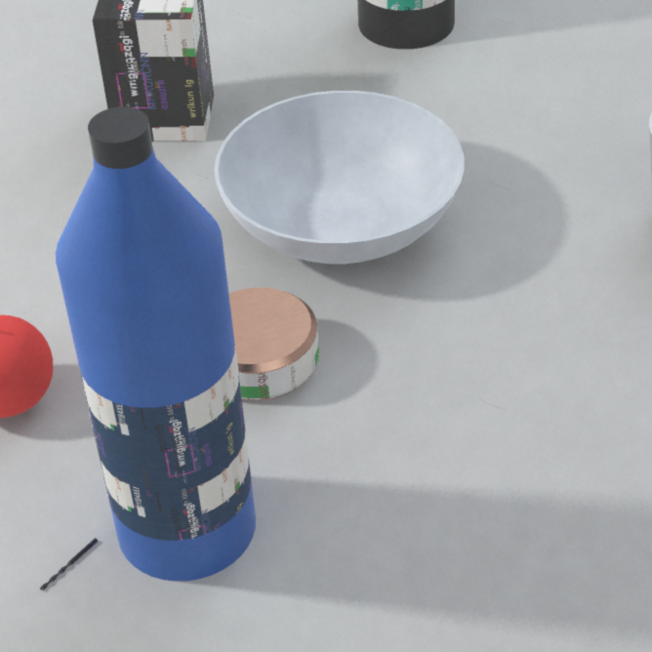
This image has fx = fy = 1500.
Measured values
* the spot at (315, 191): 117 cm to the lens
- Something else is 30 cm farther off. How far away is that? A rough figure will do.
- 147 cm.
